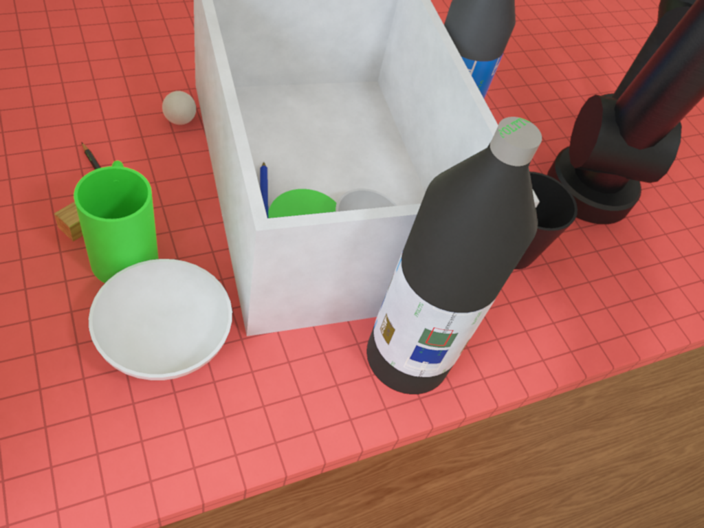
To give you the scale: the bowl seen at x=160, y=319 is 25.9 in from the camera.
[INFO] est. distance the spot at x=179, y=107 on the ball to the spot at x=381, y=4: 11.1 in
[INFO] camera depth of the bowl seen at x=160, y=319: 25.9 in
